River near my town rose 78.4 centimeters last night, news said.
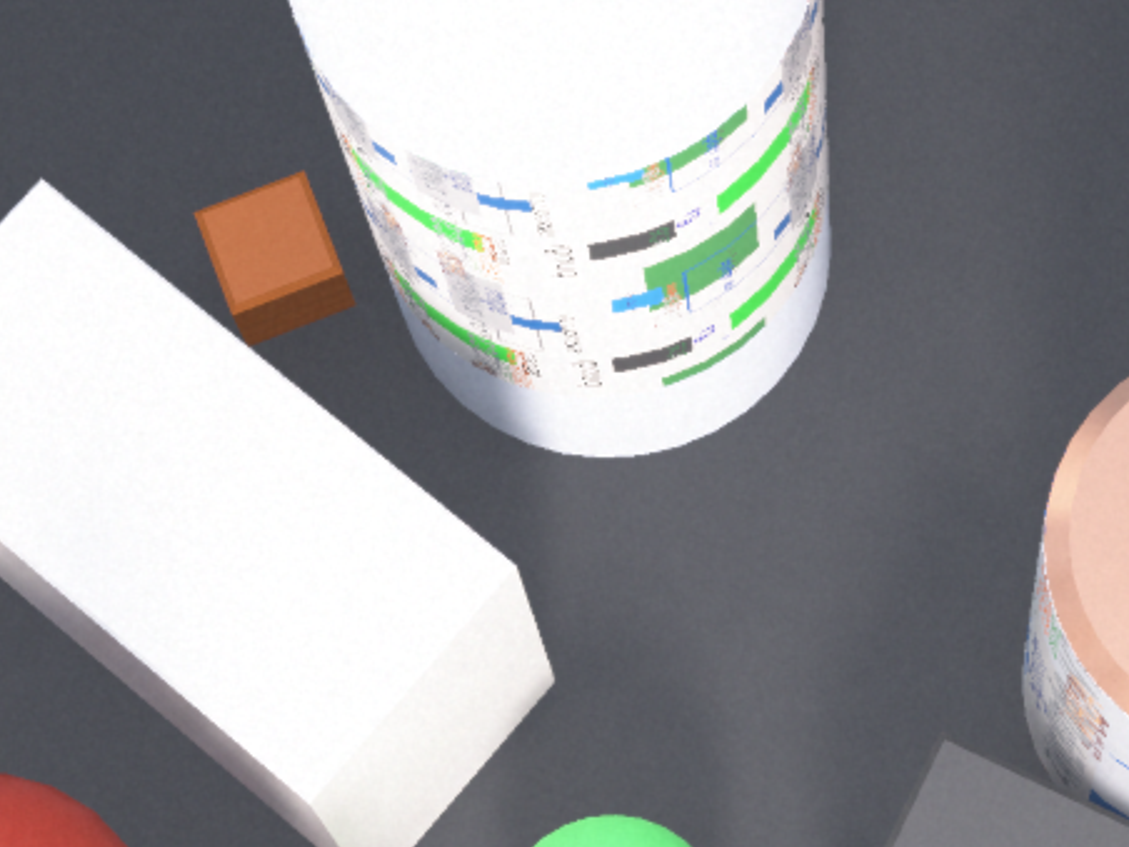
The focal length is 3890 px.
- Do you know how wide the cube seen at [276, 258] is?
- Just about 2.2 centimeters.
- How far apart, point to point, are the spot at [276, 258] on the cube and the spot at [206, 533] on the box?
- It comes to 9.8 centimeters.
